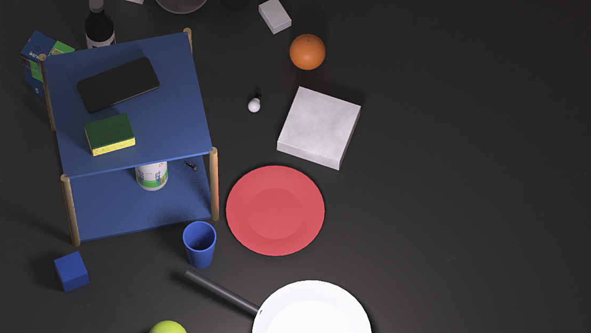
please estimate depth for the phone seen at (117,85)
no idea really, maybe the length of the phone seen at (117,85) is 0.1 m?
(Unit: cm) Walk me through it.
Actual size ≈ 15.3 cm
Edges: (82, 98), (154, 71)
Size in pixels = √((154 − 82)² + (98 − 71)²) = 77 px
Focal length ≈ 2180 px
Depth = focal length × actual size ÷ size in pixels = 2180 × 15.3 ÷ 77 = 433.2 cm
